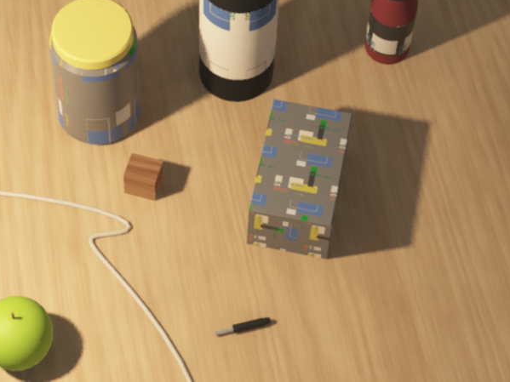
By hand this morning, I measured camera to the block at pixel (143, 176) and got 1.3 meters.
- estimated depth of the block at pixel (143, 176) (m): 1.3
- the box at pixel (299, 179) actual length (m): 0.1
